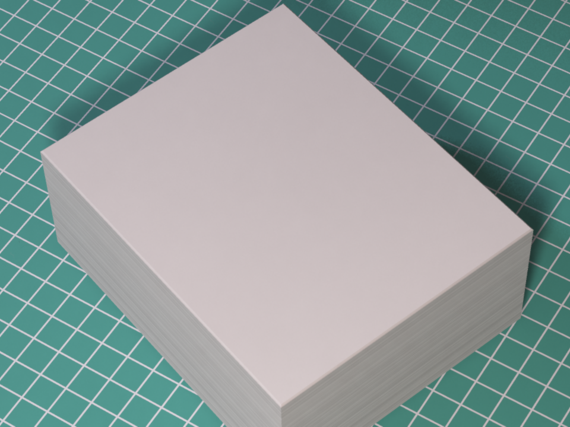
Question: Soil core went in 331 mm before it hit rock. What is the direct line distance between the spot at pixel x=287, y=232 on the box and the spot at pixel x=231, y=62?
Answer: 95 mm

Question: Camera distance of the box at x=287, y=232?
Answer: 791 mm

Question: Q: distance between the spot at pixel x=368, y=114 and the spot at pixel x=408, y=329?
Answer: 105 mm

